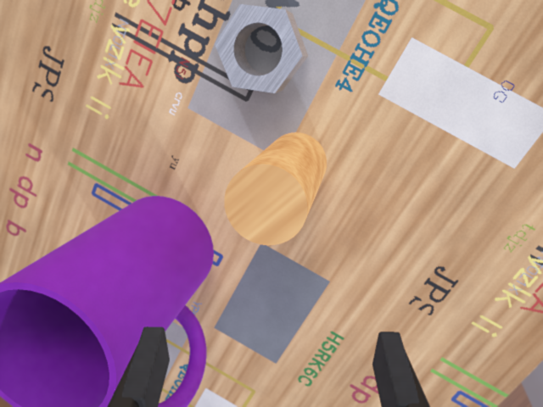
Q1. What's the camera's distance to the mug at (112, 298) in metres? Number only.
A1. 0.18

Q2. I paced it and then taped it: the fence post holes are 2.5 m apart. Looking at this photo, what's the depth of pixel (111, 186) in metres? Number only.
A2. 0.278

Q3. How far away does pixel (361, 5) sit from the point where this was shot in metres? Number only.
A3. 0.215

